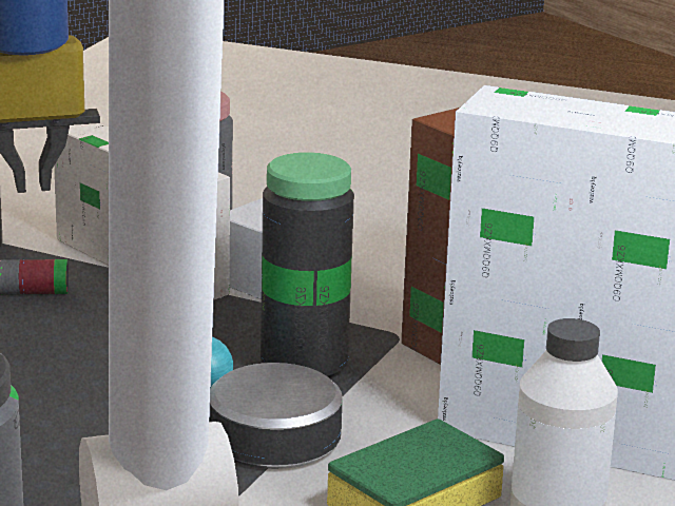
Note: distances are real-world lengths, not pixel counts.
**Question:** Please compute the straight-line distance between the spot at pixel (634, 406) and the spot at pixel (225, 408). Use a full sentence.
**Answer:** The vector from the spot at pixel (634, 406) to the spot at pixel (225, 408) has a length of 253 mm.

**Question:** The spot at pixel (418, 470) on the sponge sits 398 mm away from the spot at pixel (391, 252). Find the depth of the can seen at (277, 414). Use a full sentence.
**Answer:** The distance between the lens and the can seen at (277, 414) is 1058 mm.

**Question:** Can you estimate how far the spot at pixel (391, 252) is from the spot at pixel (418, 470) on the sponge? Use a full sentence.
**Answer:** Taking depth into account, the spot at pixel (418, 470) on the sponge and the spot at pixel (391, 252) are 398 mm apart.

